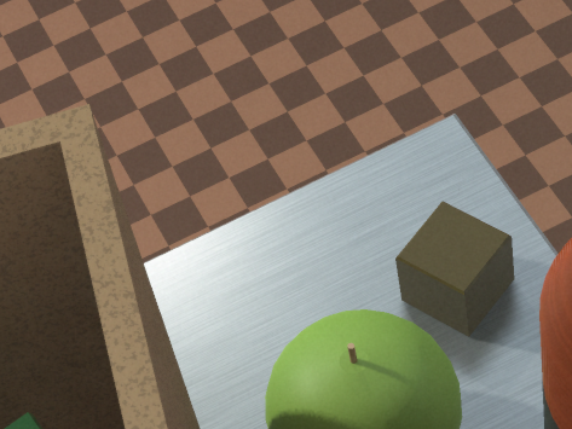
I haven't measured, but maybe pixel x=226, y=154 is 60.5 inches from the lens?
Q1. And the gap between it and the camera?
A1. roughly 74.7 inches

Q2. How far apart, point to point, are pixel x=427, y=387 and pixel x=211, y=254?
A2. roughly 5.9 inches

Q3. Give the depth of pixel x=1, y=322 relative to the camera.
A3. roughly 25.3 inches

